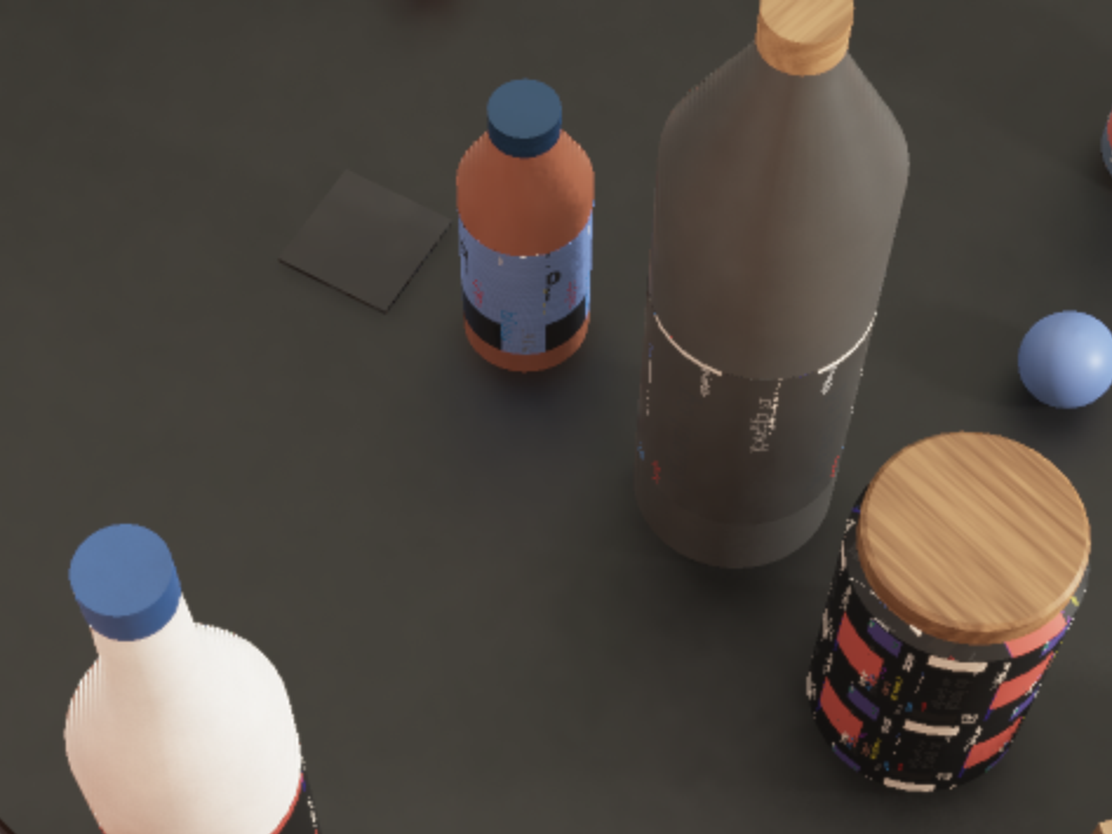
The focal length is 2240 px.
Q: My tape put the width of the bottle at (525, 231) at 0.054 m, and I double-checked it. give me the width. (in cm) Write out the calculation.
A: True span = 5.4 cm (as stated)
No estimate is needed, so the answer is 5.4 cm.
